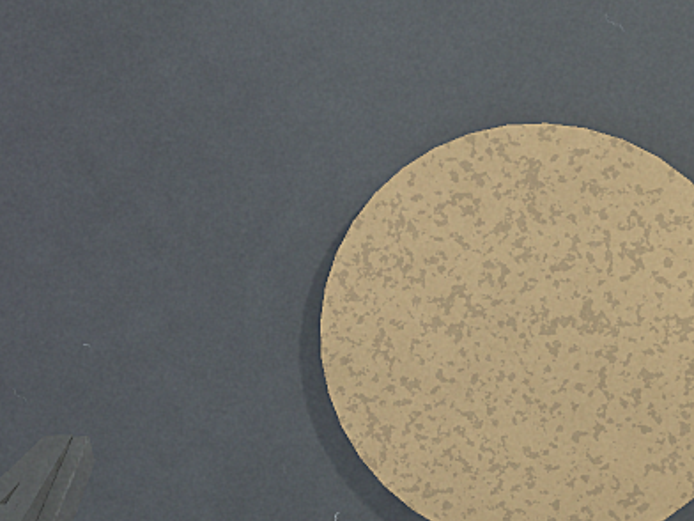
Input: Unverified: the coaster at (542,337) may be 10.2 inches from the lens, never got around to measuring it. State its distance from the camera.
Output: 6.6 inches
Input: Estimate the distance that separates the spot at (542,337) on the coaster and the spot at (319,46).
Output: 3.1 inches
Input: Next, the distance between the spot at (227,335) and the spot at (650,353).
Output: 3.6 inches
